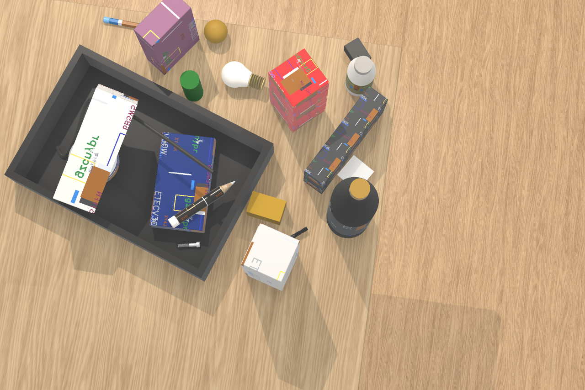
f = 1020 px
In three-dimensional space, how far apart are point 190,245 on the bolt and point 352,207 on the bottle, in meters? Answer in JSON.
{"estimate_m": 0.35}
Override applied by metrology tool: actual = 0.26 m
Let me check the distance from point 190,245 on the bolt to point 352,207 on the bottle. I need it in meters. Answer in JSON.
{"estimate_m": 0.26}
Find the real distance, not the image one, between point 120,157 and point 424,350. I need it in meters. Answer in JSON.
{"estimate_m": 0.83}
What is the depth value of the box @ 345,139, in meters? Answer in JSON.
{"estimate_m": 1.28}
